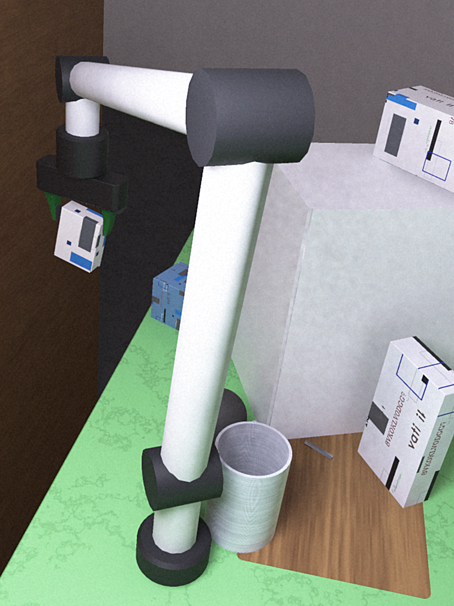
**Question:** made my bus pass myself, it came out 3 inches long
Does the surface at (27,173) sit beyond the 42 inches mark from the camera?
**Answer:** Yep

